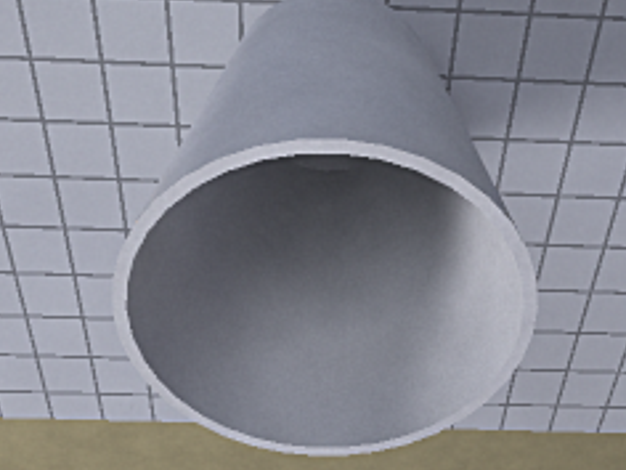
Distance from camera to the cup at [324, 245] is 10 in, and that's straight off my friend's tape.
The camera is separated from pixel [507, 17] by 10 in.
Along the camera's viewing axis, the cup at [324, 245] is 10 in out.
